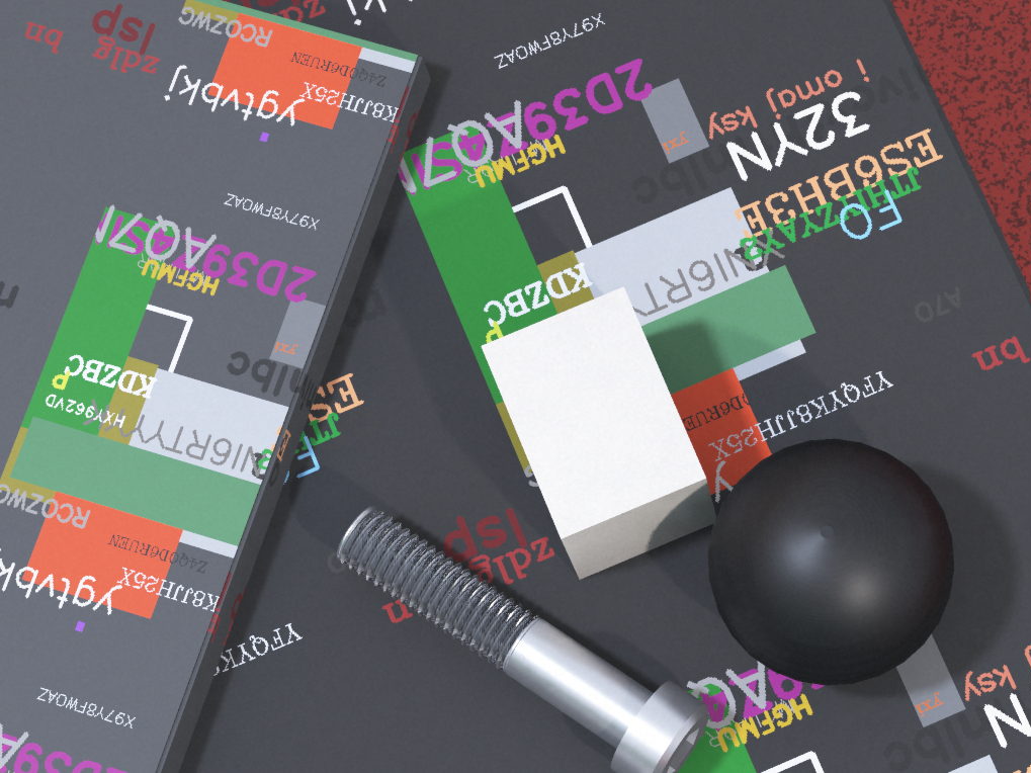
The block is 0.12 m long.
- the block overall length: 0.12 m
